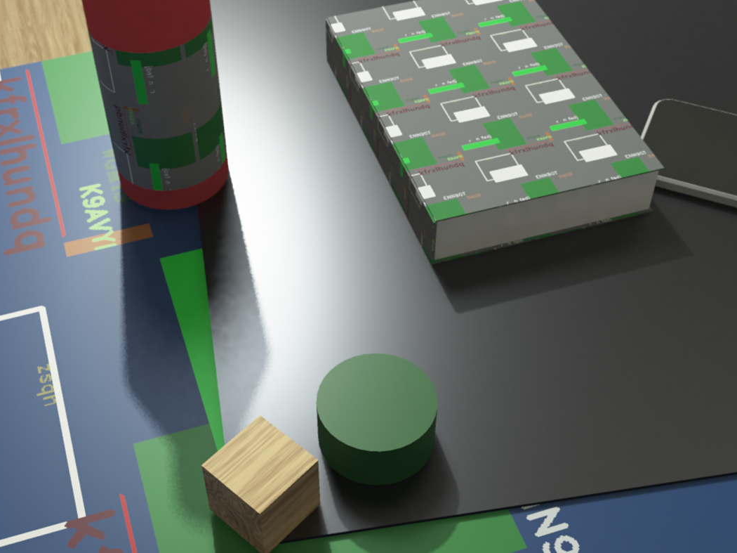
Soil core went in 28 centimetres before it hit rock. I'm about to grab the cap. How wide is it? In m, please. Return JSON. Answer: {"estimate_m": 0.054}
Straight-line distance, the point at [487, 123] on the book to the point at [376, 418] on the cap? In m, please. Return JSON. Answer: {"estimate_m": 0.215}
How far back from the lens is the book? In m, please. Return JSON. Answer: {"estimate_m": 0.643}
